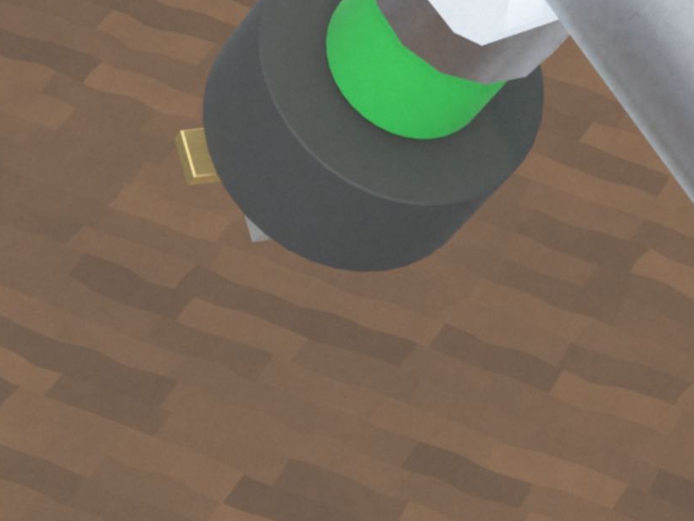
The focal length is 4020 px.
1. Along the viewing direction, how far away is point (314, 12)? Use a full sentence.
Point (314, 12) is at a depth of 1075 mm.
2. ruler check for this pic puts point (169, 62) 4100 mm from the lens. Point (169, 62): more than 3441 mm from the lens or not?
Yes
